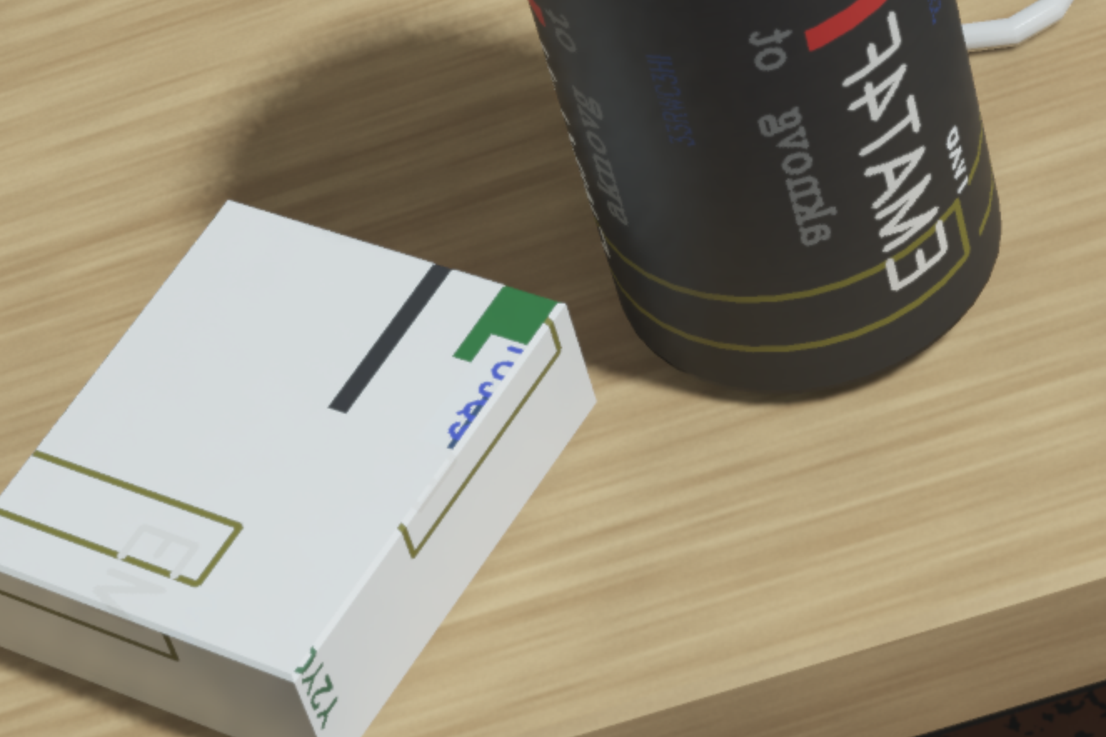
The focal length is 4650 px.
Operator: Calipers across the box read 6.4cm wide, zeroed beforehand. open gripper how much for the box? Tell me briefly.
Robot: Based on your figure, 6.4cm.
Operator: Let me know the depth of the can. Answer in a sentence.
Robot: That's 61.2cm.
